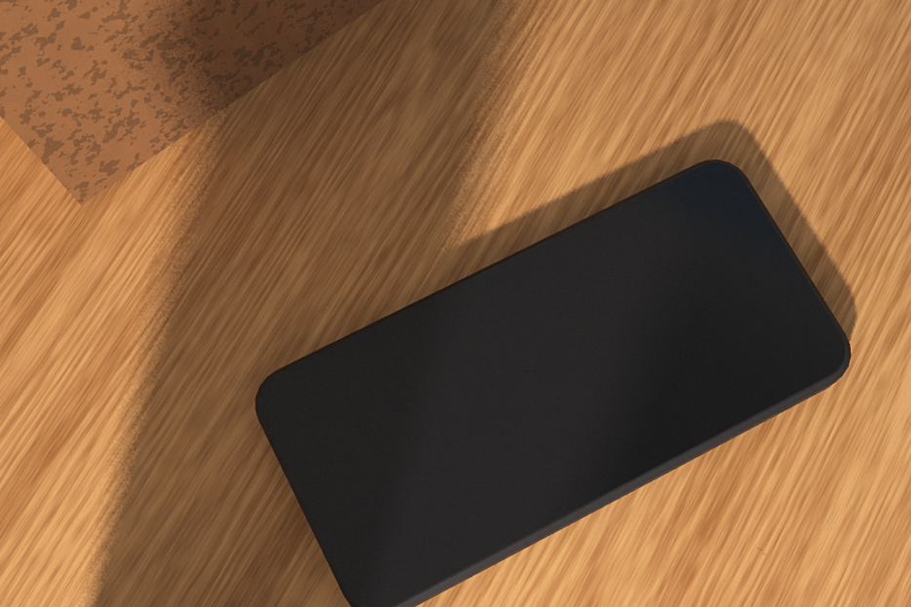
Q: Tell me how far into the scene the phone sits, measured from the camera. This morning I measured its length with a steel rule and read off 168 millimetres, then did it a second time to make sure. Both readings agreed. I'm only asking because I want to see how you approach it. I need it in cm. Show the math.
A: Physical size = 16.8 cm (as stated)
Edge pixels: (303, 510), (799, 261)
Size in pixels = √((799 − 303)² + (510 − 261)²) = 555 px
Focal length ≈ 1090 px
Depth = focal length × physical size / size in pixels = 1090 × 16.8 / 555 = 33.0 cm
